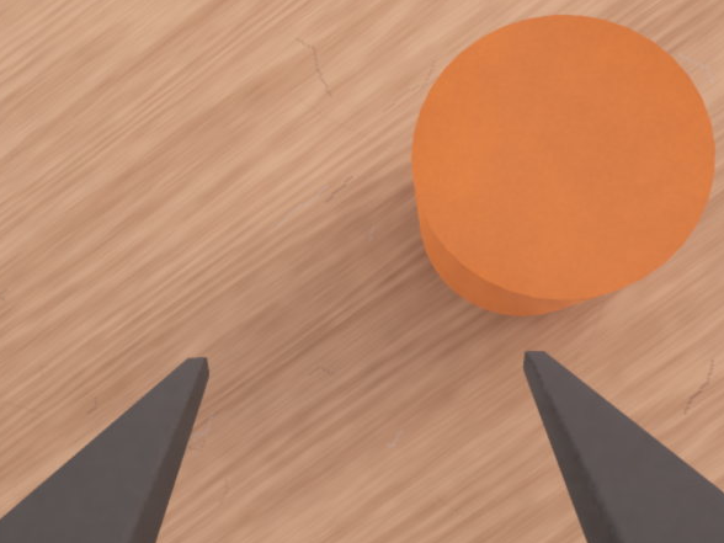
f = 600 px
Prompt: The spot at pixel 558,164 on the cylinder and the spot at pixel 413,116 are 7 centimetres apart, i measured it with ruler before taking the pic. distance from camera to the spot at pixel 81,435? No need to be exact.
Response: approximately 18 centimetres

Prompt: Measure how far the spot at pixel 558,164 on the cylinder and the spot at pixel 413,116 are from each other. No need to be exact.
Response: 7 centimetres

